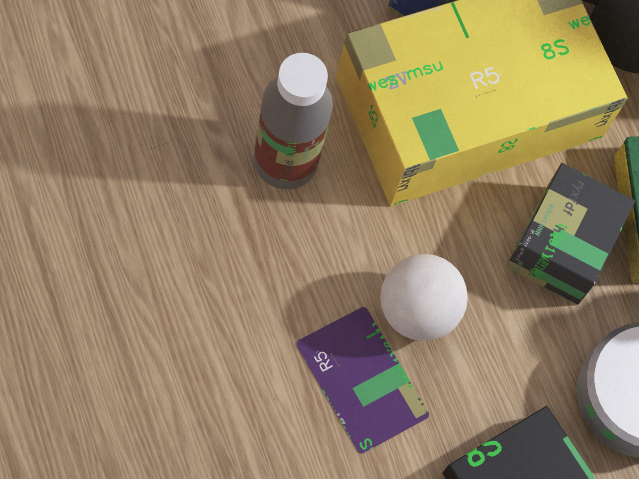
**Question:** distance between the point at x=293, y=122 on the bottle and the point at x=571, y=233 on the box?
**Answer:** 20.2 cm

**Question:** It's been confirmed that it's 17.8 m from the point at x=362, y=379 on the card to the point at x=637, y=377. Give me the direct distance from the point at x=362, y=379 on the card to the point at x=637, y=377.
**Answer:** 17.8 m can't be right. It looks like about 17.8 cm.

